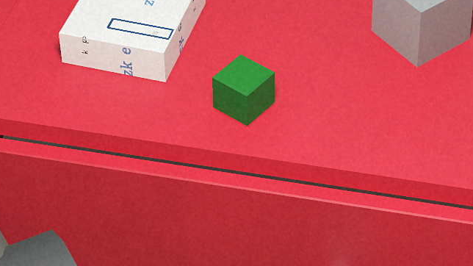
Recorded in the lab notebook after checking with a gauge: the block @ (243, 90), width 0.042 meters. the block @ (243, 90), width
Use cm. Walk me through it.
Physical size = 4.2 cm (as stated)
There's nothing to calculate: the width is 4.2 cm.
